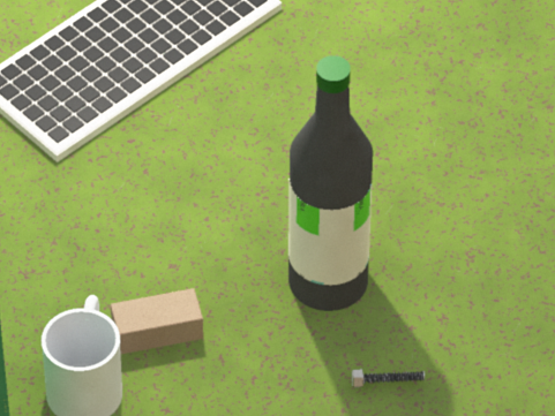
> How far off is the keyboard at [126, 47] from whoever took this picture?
roughly 3.37 metres
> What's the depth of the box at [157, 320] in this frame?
roughly 3.13 metres
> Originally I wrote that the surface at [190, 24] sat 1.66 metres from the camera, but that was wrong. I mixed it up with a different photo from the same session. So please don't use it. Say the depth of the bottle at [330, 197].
roughly 3.05 metres
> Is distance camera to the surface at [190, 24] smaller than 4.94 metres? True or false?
true
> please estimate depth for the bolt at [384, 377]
roughly 3.12 metres
